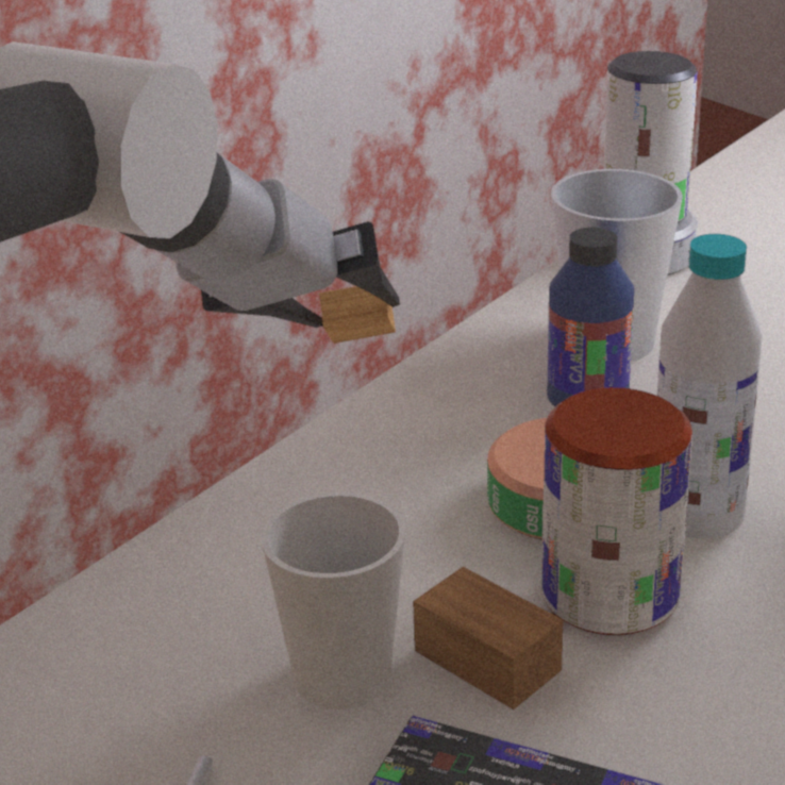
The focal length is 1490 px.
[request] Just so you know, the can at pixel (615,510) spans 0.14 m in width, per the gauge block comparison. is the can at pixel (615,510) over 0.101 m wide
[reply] yes
